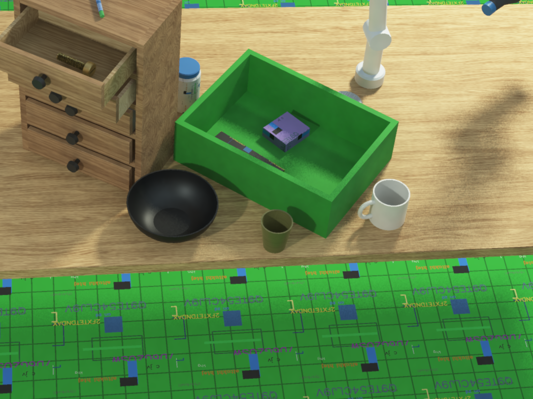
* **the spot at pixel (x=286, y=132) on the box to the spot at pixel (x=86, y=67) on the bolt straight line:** 0.6 m.
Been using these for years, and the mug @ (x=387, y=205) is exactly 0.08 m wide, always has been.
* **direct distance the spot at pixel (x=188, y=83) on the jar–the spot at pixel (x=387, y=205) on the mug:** 0.52 m.
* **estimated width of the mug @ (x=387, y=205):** 0.08 m.
